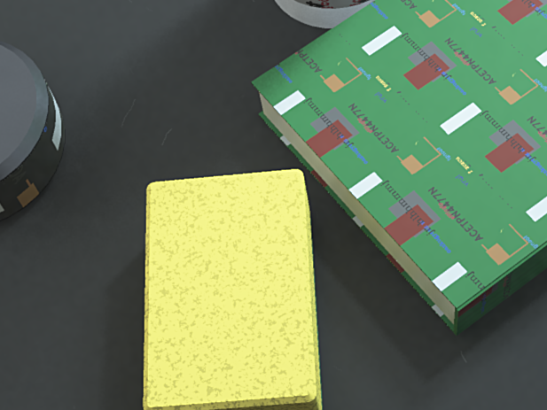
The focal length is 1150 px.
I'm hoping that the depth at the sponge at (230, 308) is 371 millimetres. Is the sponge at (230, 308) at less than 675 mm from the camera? yes
